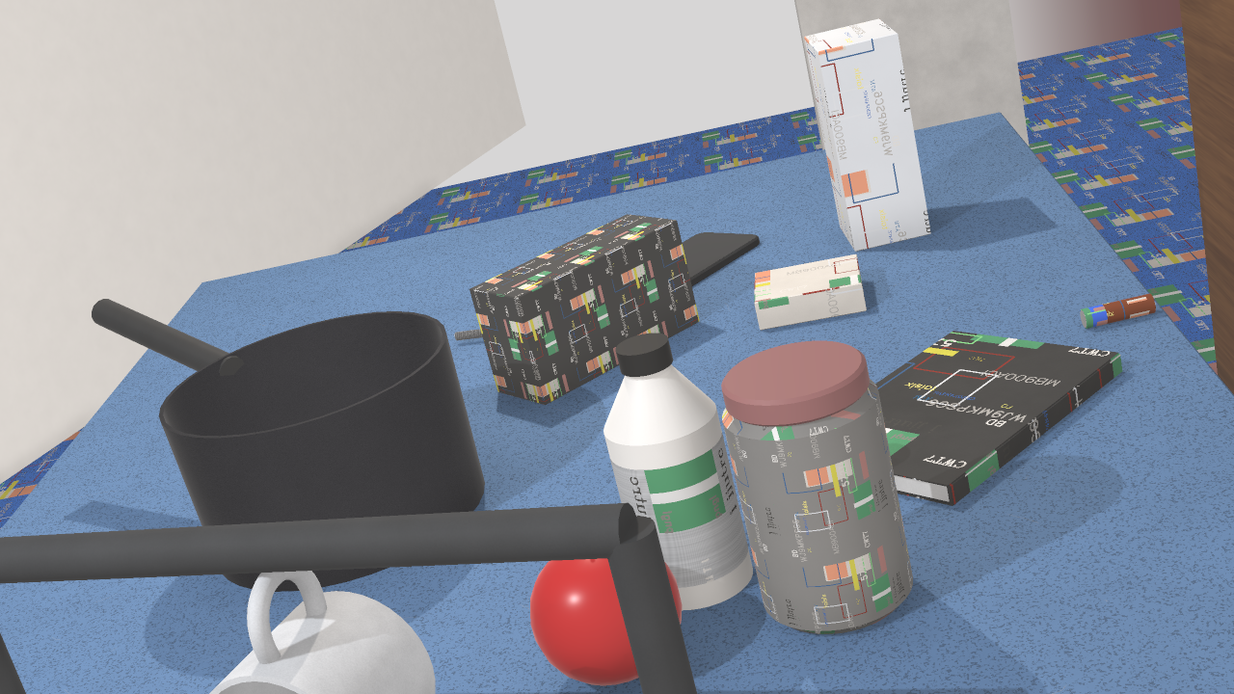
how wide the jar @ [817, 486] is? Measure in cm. 8.1
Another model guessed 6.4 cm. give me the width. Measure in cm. 8.1
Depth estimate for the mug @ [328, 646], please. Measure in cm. 73.8
